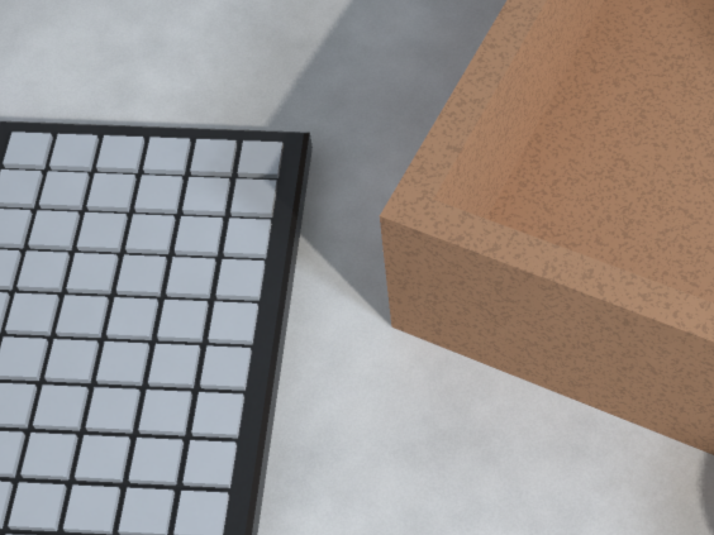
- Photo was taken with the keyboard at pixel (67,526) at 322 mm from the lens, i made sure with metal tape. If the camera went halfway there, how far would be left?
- 161 mm.
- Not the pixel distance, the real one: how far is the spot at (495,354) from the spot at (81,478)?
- 113 mm.
